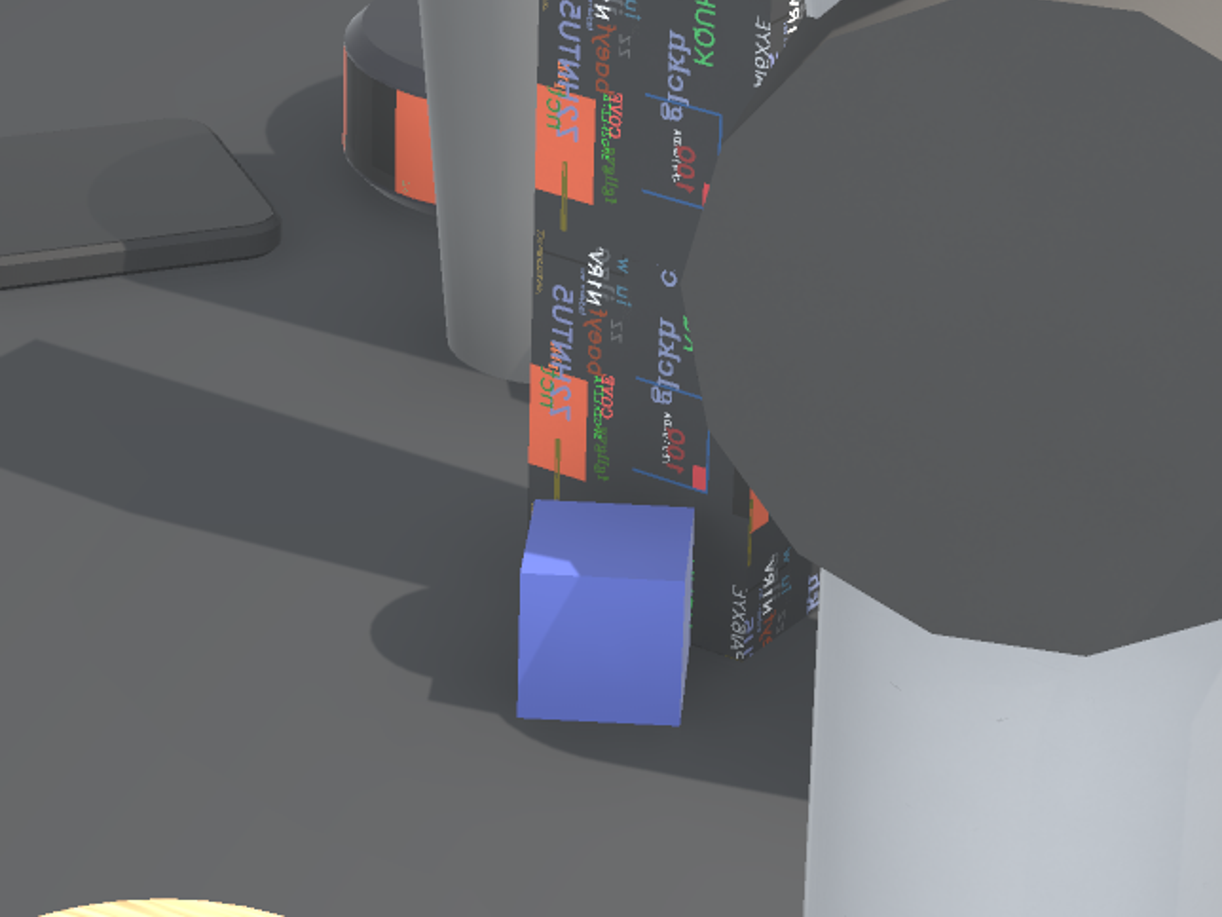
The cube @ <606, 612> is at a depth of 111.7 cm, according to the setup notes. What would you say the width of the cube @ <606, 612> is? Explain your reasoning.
Distance = 111.7 cm (from the question)
Endpoints: (520, 608), (689, 616)
Size in the image = √((689 − 520)² + (616 − 608)²) = 169 px
Focal length ≈ 4770 px
Actual size = distance × size in the image ÷ focal length = 111.7 × 169 ÷ 4770 = 4.0 cm
